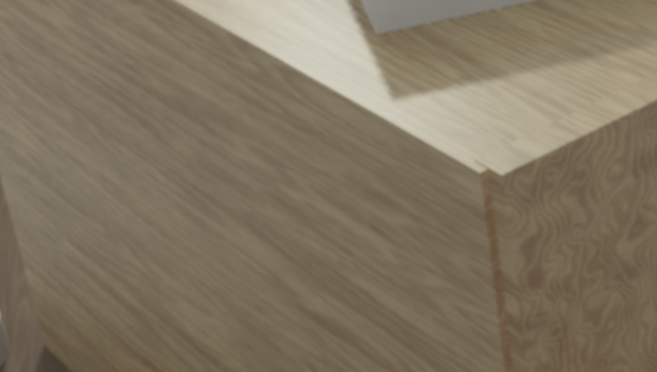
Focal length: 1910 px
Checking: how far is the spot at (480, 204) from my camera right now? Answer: about 65.8 cm
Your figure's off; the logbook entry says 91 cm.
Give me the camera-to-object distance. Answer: 91 cm
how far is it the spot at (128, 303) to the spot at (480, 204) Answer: about 55.9 cm
